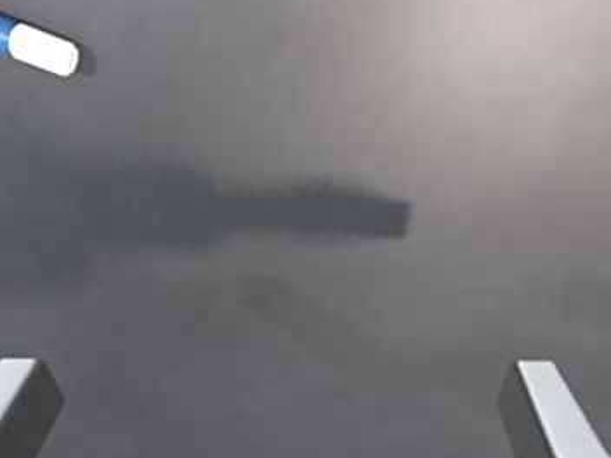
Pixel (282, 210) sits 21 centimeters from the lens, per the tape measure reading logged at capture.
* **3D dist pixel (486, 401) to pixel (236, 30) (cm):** 24.8
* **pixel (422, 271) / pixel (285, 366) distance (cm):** 9.9
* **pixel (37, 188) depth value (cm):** 20.9
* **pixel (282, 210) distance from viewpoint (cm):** 21
